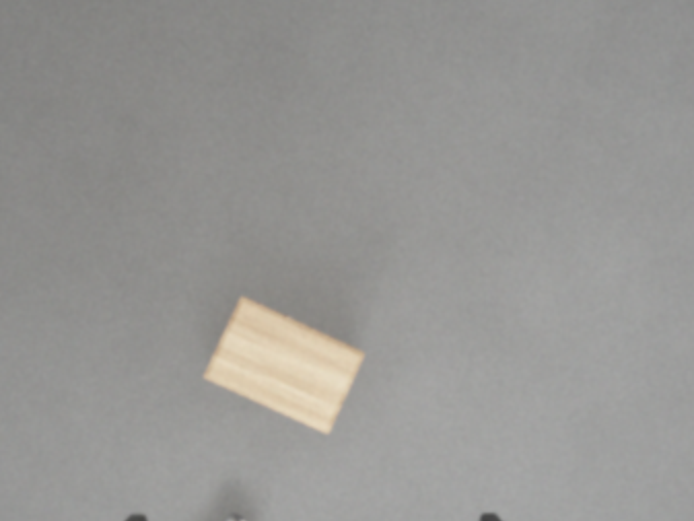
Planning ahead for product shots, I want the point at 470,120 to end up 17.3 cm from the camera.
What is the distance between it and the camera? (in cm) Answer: 22.7
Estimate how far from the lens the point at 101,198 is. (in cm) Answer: 21.8
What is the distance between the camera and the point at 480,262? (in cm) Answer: 22.4
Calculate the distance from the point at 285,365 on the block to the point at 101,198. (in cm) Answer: 7.4
